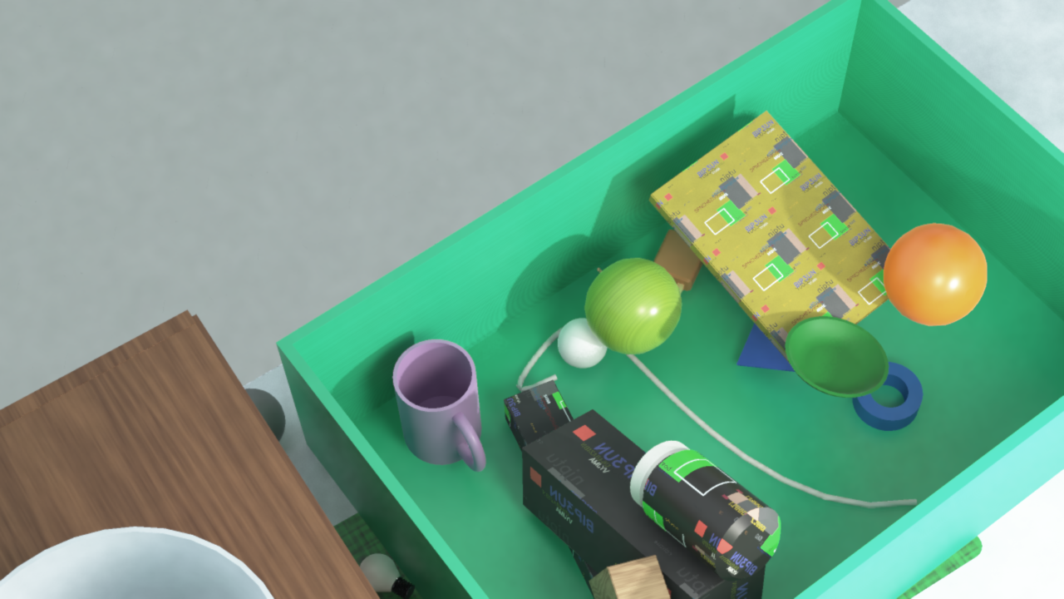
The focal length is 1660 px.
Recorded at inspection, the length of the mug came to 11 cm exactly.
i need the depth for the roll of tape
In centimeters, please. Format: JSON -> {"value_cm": 139}
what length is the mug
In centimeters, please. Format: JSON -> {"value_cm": 11}
